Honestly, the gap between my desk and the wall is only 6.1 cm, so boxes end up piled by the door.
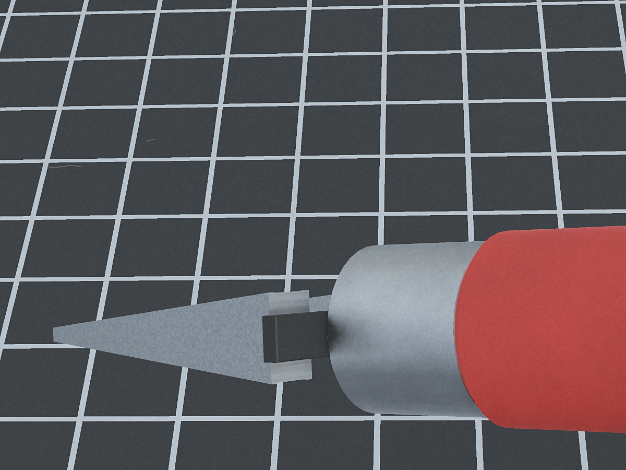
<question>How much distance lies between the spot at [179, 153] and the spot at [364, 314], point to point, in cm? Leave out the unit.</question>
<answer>51.6</answer>
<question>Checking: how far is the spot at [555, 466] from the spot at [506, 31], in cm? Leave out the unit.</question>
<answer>36.8</answer>
